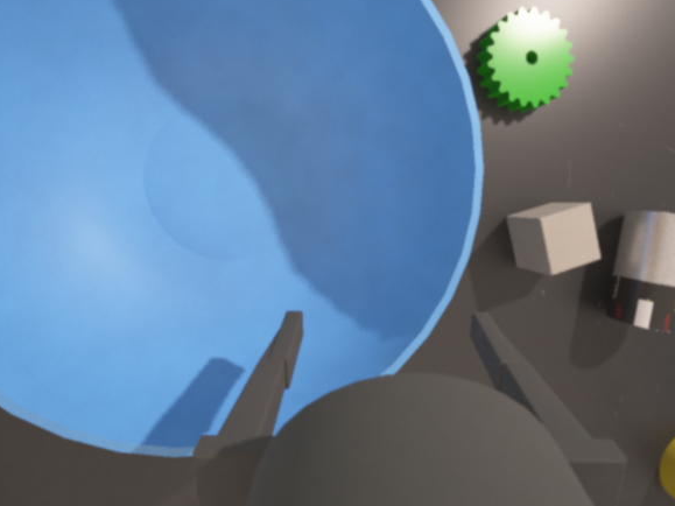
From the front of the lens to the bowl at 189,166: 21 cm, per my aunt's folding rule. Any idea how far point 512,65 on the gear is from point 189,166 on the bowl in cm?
18.6 cm
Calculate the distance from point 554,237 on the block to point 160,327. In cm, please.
20.7 cm
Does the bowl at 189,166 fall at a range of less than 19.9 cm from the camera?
Nope
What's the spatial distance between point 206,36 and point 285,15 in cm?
3.9 cm
